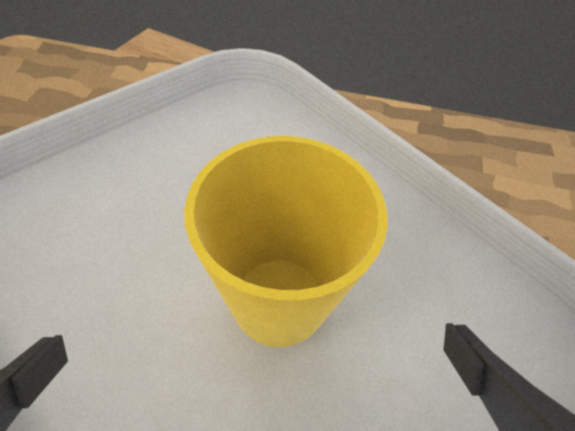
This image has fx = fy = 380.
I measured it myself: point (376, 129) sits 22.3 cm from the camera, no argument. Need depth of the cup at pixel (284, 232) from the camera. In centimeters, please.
~17.2 cm
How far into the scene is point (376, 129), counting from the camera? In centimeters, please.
22.3 cm
